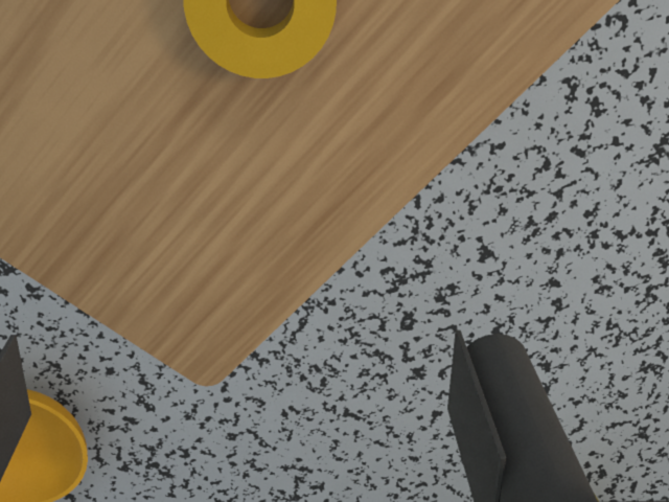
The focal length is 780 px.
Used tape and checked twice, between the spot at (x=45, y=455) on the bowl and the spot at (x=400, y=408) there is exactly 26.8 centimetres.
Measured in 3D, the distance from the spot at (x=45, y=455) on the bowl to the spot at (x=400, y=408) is 26.8 centimetres.
